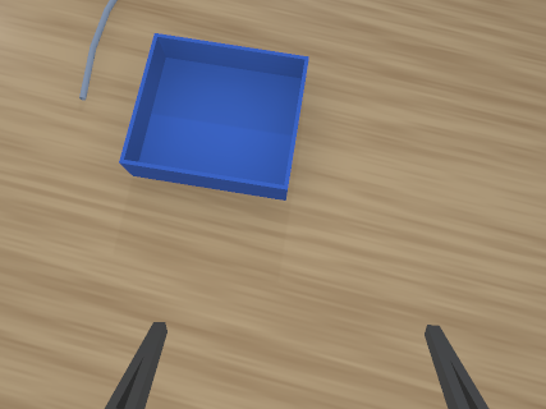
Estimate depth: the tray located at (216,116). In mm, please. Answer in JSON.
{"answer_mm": 277}
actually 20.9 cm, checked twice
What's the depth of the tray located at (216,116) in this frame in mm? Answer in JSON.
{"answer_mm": 209}
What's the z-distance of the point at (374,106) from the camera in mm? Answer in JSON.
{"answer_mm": 214}
